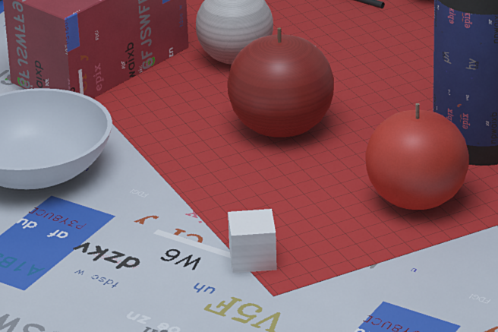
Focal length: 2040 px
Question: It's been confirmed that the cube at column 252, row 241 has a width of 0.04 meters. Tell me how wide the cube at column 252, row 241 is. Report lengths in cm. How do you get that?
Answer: Actual span = 4.0 cm (given)
So the width is 4.0 cm.
